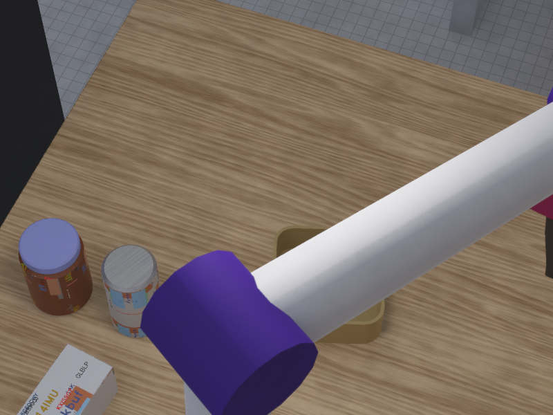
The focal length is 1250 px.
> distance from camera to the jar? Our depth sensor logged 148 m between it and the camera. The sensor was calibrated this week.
That 148 m doesn't fit this picture. I'd estimate 148 centimeters.
